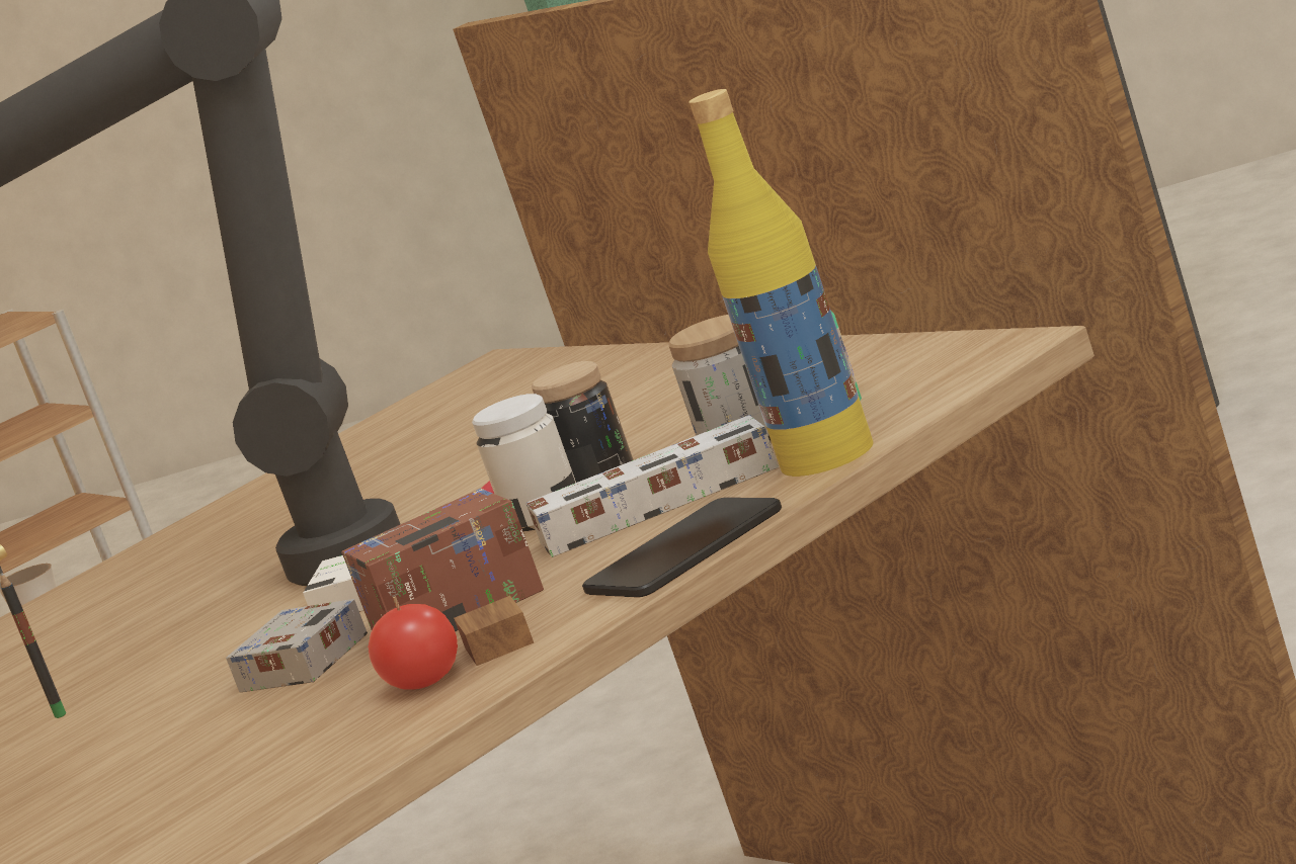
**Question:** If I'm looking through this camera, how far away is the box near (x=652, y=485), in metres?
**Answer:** 2.32 m

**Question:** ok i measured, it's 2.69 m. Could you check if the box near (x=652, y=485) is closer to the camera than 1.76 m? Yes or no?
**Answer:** No

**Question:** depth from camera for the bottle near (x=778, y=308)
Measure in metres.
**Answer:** 2.62 m

